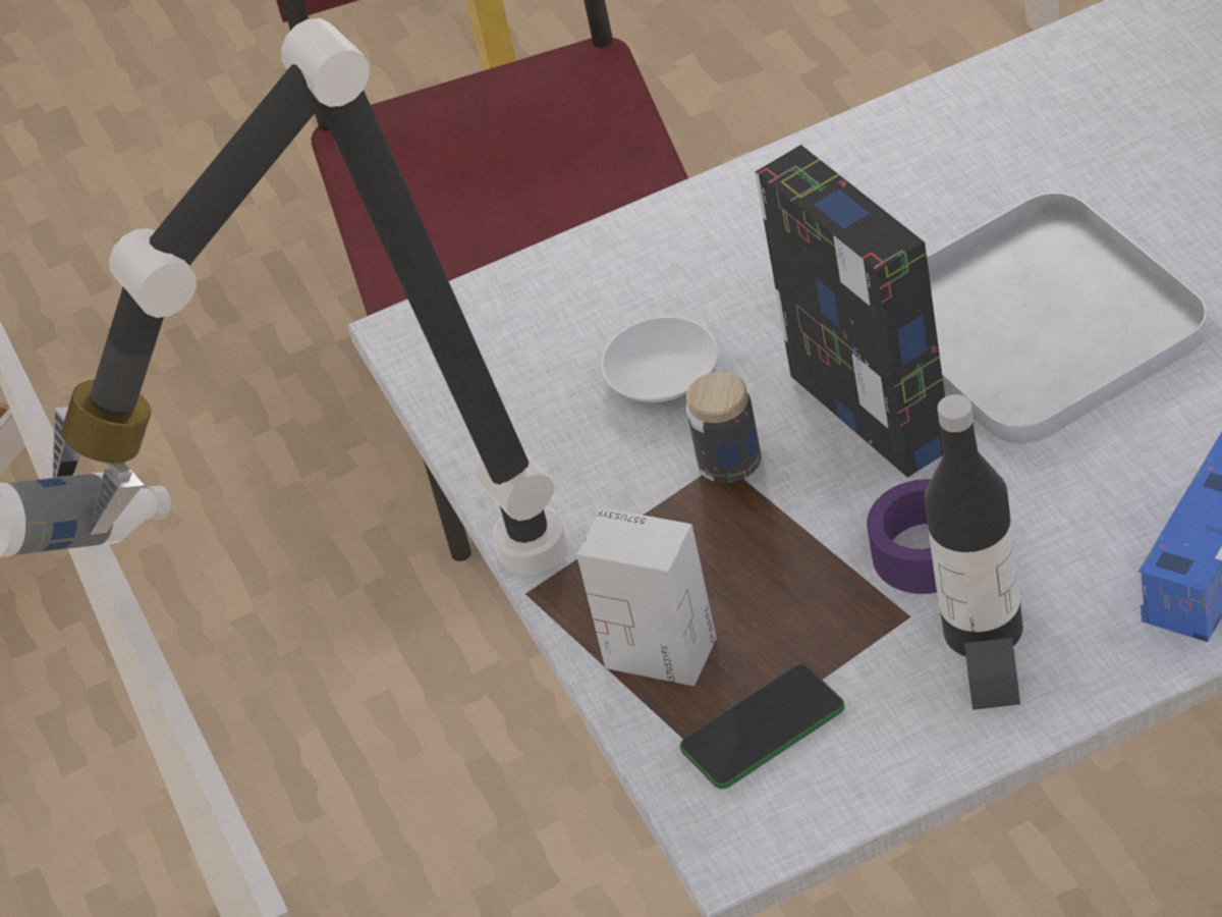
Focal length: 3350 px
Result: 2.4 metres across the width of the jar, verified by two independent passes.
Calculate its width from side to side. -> Roughly 0.06 metres. The 2.4 metres figure must have the wrong number or unit.
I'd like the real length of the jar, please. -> ~0.11 metres
